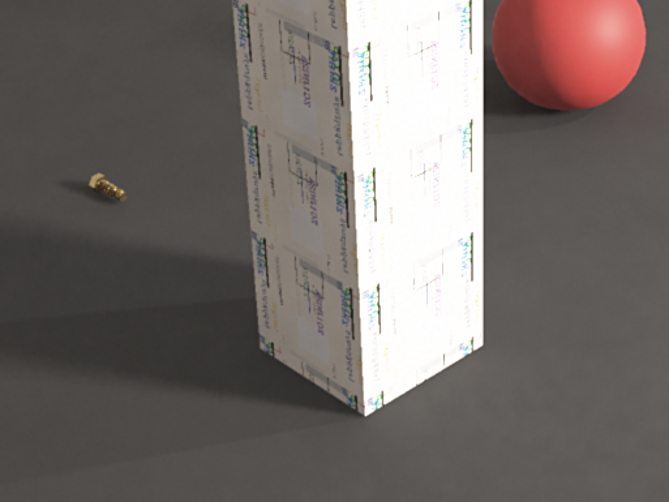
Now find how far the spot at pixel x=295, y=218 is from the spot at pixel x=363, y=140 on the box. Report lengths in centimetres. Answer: 5.9 centimetres.
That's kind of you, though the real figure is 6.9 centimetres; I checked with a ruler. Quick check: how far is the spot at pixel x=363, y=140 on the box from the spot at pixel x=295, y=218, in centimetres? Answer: 6.9 centimetres.
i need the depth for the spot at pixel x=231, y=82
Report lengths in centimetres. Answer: 110.5 centimetres.
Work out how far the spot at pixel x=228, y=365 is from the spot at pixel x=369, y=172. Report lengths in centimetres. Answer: 15.2 centimetres.
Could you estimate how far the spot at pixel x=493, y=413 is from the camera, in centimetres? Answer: 81.2 centimetres.
